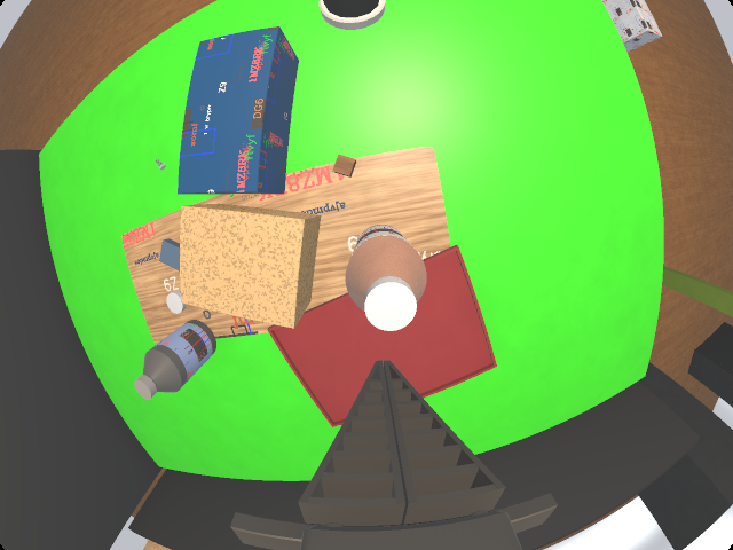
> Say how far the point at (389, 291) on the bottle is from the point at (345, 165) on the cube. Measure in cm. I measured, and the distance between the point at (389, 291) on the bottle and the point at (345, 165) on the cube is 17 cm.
17 cm
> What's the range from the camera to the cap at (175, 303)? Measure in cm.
About 30.4 cm
